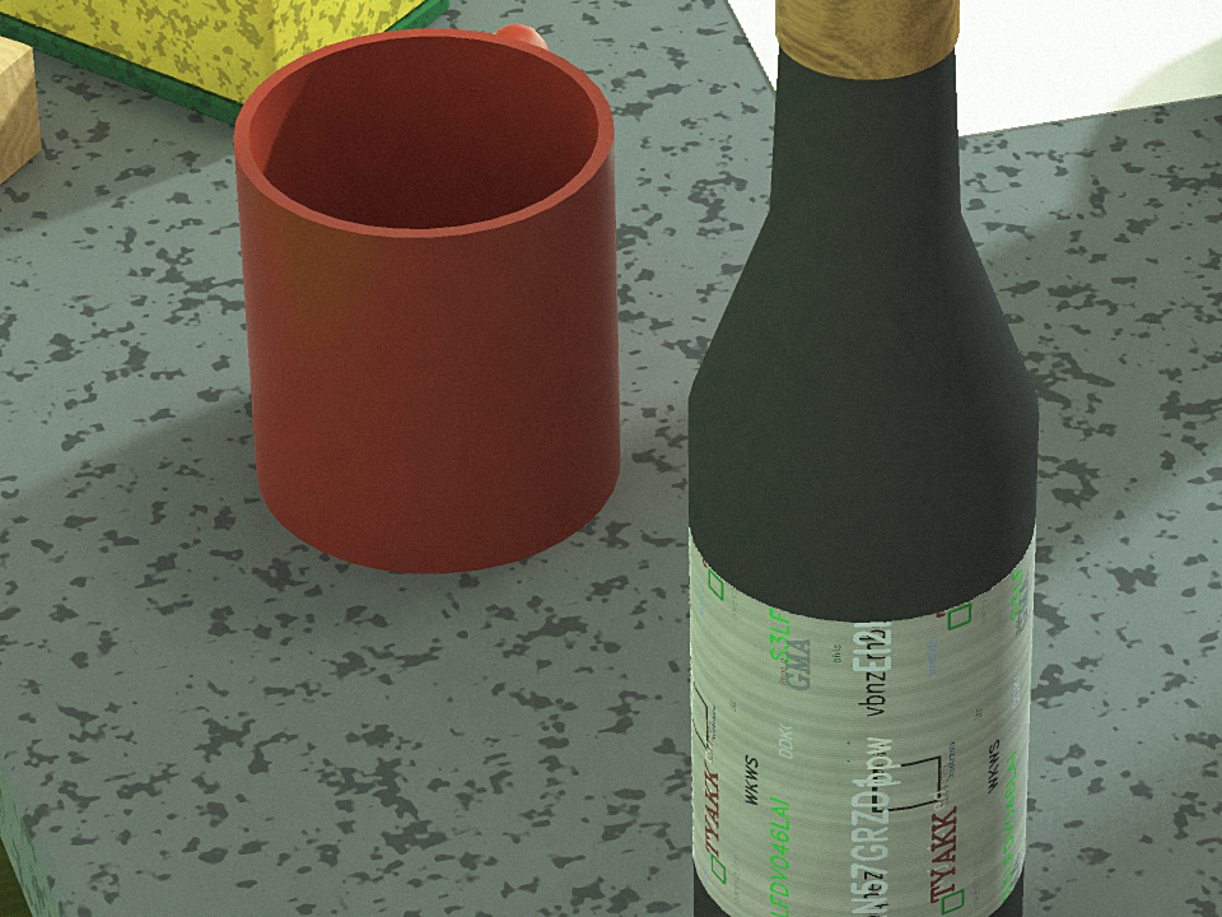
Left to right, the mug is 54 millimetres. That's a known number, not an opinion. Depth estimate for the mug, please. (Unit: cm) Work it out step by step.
Actual span = 5.4 cm (as stated)
Edge pixels: (246, 311), (617, 289)
Span in the image = √((617 − 246)² + (311 − 289)²) = 372 px
Focal length ≈ 5660 px
Depth = focal length × actual span ÷ span in the image = 5660 × 5.4 ÷ 372 = 82.2 cm
